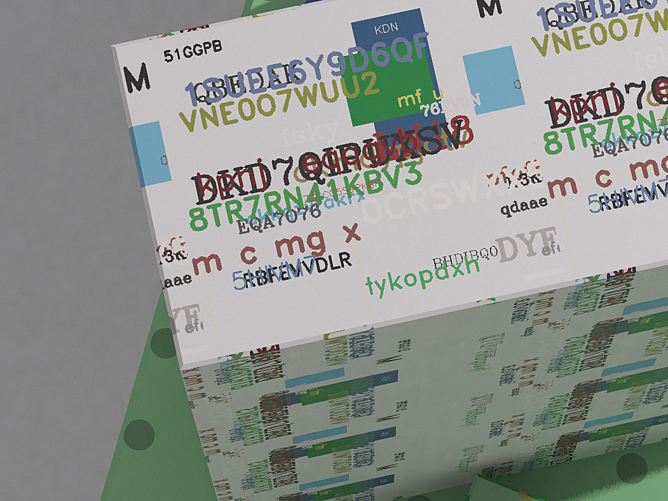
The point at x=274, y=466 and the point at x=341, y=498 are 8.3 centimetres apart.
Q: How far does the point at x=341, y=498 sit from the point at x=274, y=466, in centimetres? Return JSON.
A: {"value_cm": 8.3}
